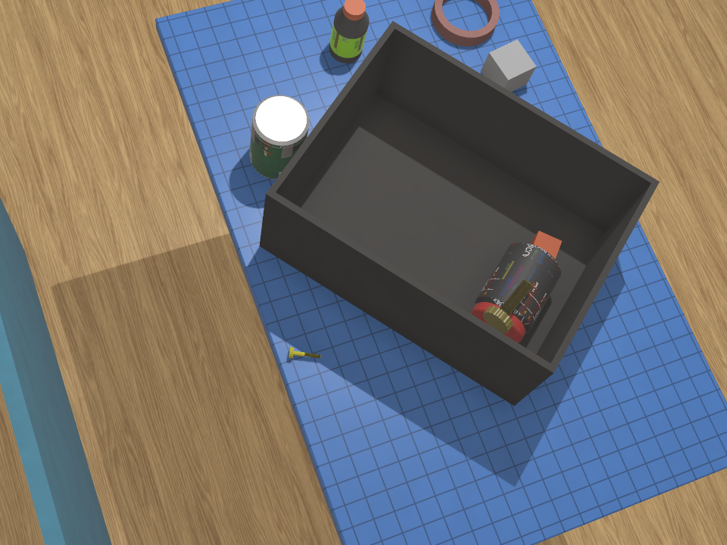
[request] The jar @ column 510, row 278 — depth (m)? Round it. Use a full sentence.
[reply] The jar @ column 510, row 278 has a depth from the camera of 1.3 m.
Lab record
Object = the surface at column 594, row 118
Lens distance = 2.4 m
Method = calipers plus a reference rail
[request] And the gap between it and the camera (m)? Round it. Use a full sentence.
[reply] The surface at column 594, row 118 sits 2.4 m from the camera.
